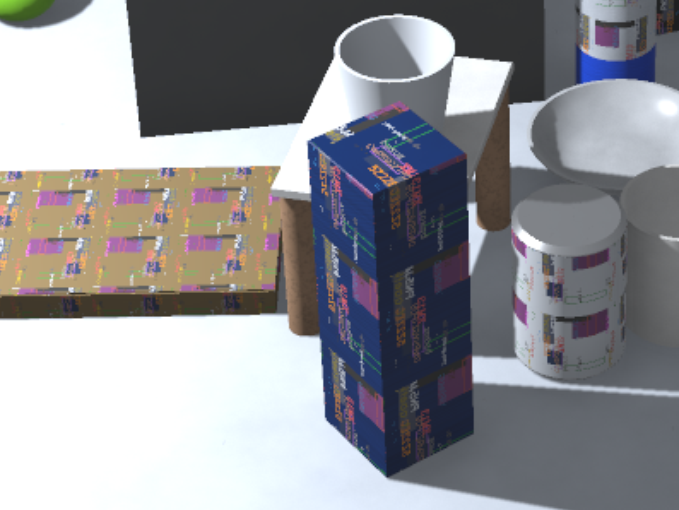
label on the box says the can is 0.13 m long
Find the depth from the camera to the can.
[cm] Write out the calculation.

True size ≈ 13.0 cm (as stated)
Opposite edges: (569, 183), (569, 379)
Size in the image = 379 - 183 = 196 px
Focal length ≈ 2720 px
Distance = focal length · true size / size in the image = 2720 · 13.0 / 196 = 180.4 cm
